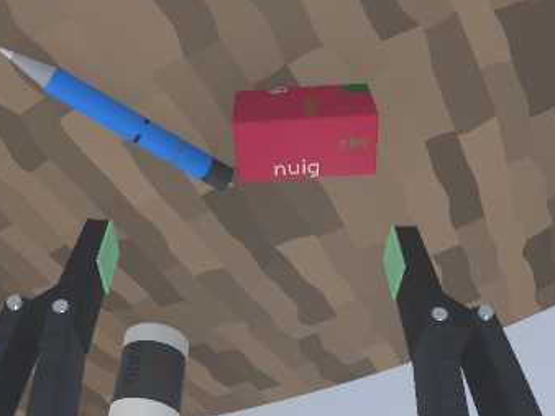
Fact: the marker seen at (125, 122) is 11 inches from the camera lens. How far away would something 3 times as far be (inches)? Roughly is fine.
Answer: 33 inches
